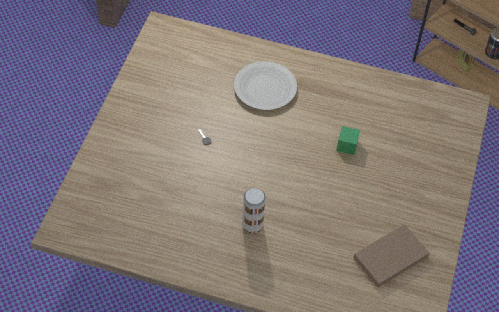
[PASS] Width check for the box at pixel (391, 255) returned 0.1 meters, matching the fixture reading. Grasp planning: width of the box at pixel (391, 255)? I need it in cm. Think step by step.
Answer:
True span = 10.0 cm (your figure)
Answer: 10.0 cm
